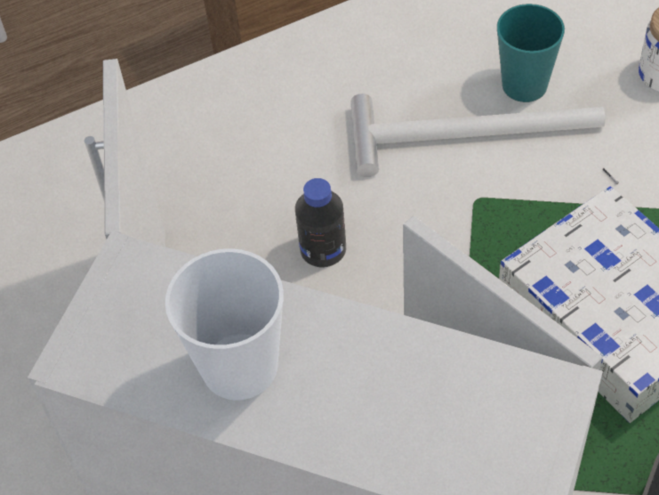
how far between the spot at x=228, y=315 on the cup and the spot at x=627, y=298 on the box Around 49.4 centimeters.
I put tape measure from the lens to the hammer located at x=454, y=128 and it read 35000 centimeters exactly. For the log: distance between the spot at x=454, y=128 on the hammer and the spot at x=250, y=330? Around 56.9 centimeters.
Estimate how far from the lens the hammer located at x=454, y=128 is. Roughly 153.8 centimeters. The 35000 centimeters figure must have the wrong number or unit.
